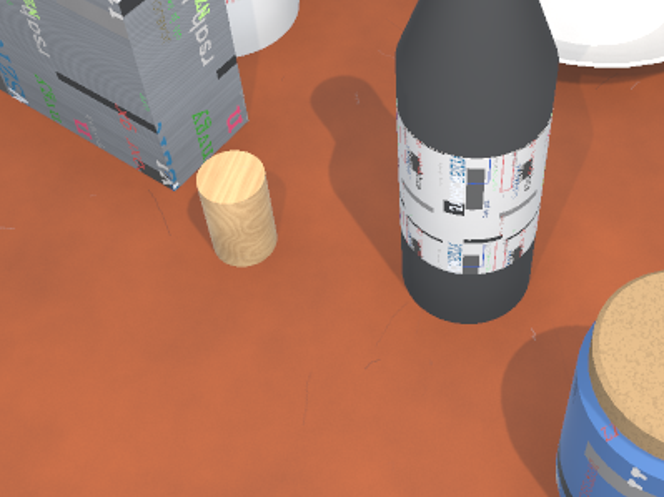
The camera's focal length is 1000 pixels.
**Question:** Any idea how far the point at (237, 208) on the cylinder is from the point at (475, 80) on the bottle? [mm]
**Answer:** Approximately 148 mm

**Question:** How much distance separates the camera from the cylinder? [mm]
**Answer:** Approximately 444 mm

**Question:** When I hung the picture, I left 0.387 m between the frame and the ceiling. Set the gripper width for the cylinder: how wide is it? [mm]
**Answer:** Approximately 29 mm

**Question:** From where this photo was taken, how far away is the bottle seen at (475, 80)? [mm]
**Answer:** Approximately 342 mm

